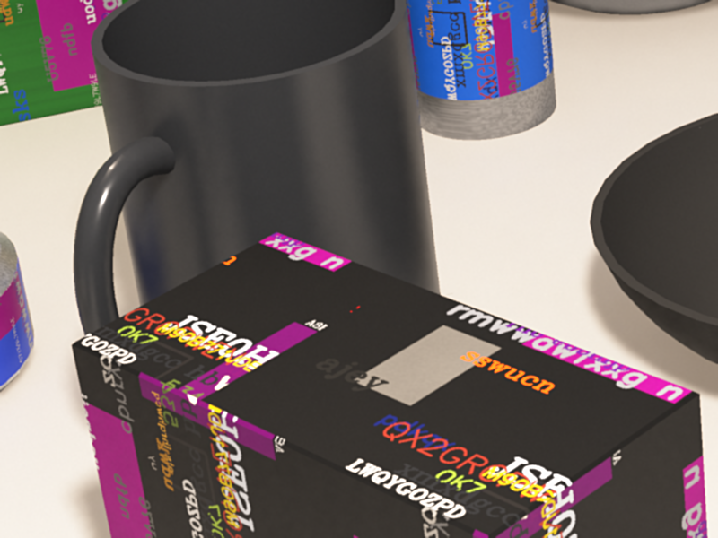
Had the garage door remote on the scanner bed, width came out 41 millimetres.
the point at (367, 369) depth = 488 millimetres
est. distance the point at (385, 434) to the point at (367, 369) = 27 millimetres
